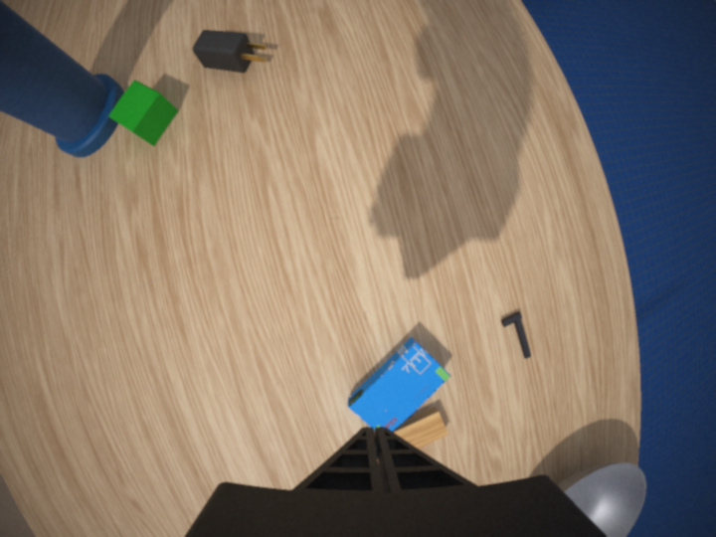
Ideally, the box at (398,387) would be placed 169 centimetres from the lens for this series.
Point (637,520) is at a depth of 113 centimetres.
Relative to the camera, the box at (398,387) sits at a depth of 24 centimetres.
